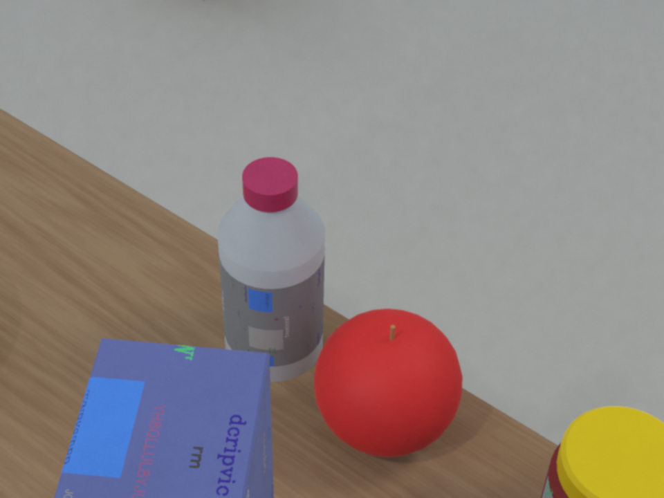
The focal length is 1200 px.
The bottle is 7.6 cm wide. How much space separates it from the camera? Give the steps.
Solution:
Actual size = 7.6 cm (given)
Opposite edges: (220, 269), (324, 269)
Size in the image = 324 - 220 = 104 px
Distance = focal length * actual size / size in the image = 1200 * 7.6 / 104 = 87.7 cm
